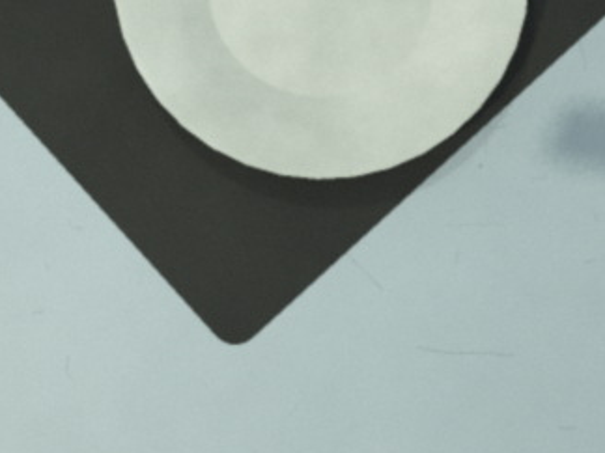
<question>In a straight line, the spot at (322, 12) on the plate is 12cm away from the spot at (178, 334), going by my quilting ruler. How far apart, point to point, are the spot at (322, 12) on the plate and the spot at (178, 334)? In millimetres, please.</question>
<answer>120</answer>
